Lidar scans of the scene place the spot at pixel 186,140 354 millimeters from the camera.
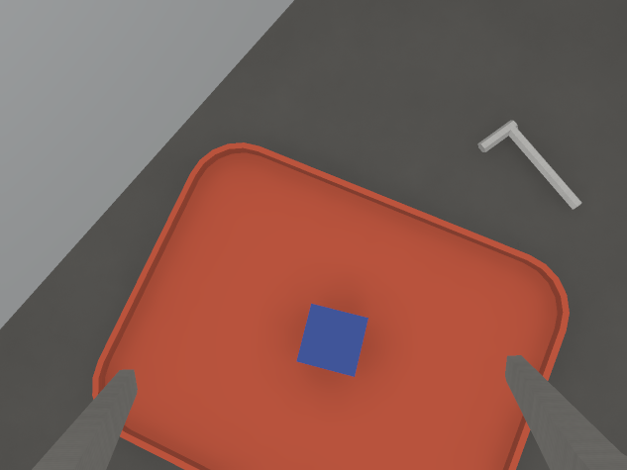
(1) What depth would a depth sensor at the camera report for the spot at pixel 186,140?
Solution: 354 millimeters
